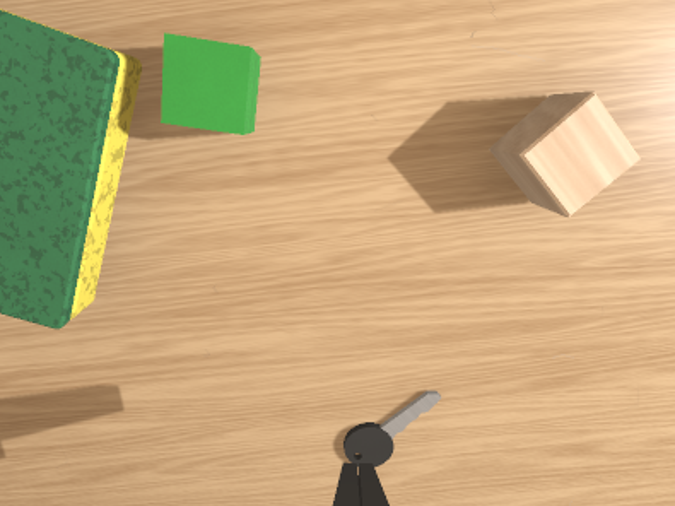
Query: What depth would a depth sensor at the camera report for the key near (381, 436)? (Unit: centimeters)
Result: The camera sees the key near (381, 436) at a depth of 20.5 centimeters.
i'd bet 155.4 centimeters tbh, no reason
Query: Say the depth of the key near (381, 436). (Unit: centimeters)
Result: The camera is separated from the key near (381, 436) by 20.5 centimeters.
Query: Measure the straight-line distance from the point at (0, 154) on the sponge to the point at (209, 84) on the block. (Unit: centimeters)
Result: A string stretched from the point at (0, 154) on the sponge to the point at (209, 84) on the block would measure 7.1 centimeters.
